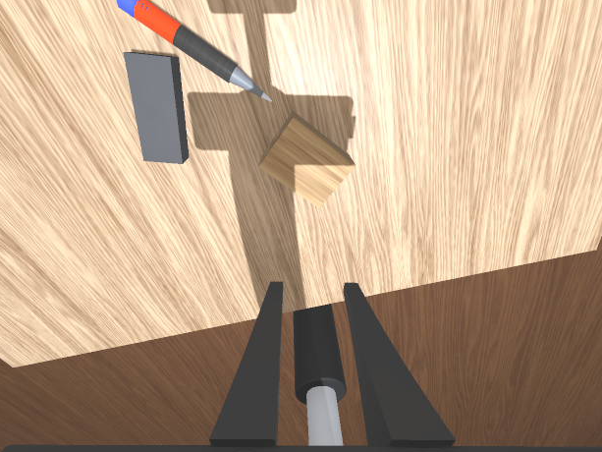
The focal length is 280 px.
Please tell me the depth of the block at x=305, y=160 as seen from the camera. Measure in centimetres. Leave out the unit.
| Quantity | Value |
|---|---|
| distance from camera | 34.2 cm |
34.2
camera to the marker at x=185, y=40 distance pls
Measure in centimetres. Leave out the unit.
29.2
